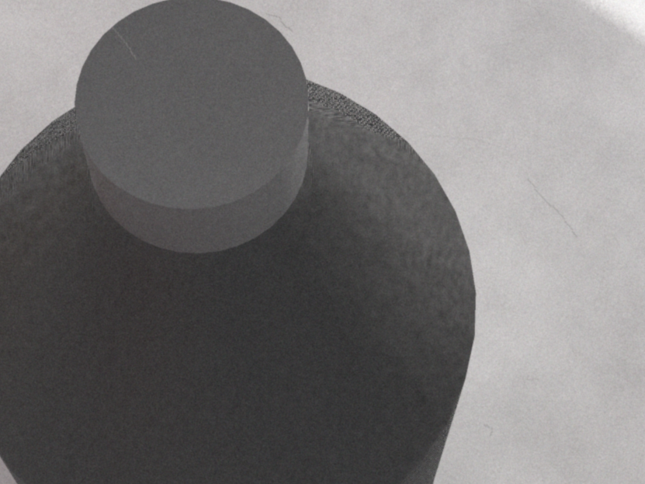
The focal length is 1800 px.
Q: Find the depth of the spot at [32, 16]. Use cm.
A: 58.4 cm
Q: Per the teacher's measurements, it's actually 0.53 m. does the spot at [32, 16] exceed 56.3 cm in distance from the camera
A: no
